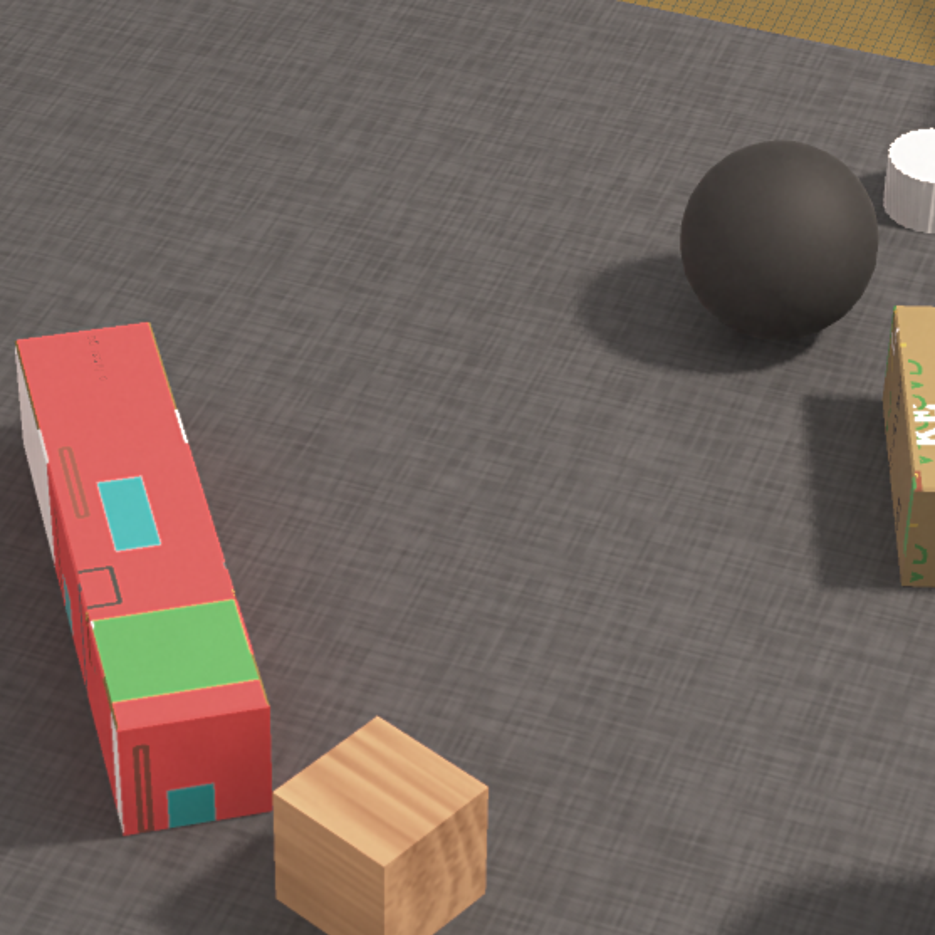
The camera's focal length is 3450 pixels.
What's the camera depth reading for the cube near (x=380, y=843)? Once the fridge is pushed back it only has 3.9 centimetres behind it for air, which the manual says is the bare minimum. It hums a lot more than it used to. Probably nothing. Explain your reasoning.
Actual span ≈ 6.4 cm
Opposite edges: (290, 779), (470, 903)
Span in the image = sqrt((470 - 290)^2 + (903 - 779)^2) = 219 px
Distance from the camera = focal length * actual span / span in the image = 3450 * 6.4 / 219 = 100.8 cm
